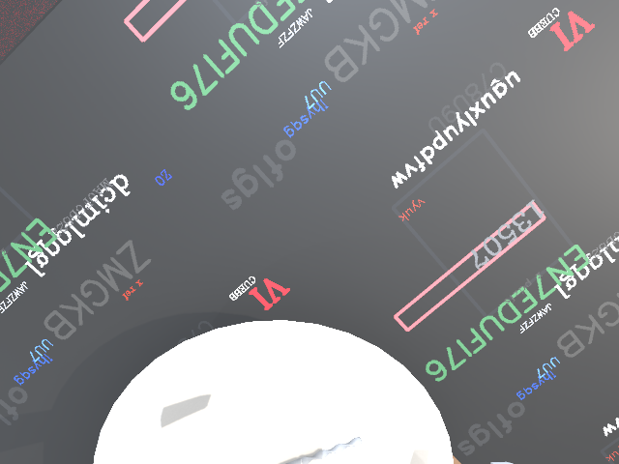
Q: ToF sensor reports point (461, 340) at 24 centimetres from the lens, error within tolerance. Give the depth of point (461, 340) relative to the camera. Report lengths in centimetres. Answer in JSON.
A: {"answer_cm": 24}
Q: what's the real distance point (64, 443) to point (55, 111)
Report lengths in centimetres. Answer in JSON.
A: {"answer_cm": 18.4}
